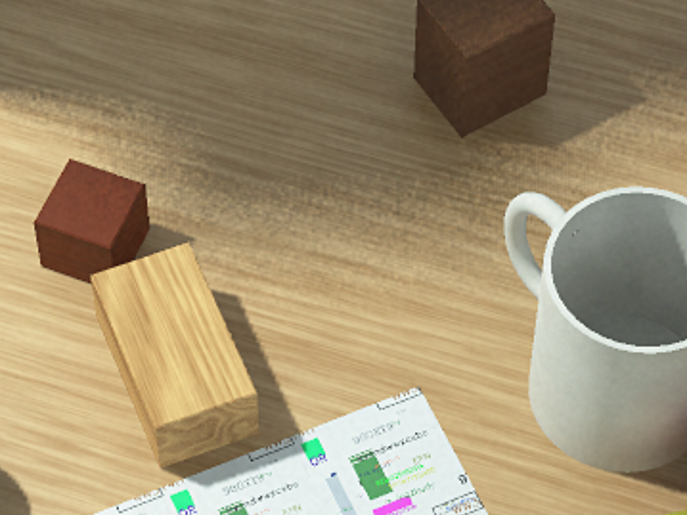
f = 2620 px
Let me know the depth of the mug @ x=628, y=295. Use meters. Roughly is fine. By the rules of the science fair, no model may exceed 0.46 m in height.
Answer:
1.19 m
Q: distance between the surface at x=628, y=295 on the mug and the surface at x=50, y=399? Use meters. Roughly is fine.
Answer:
0.27 m
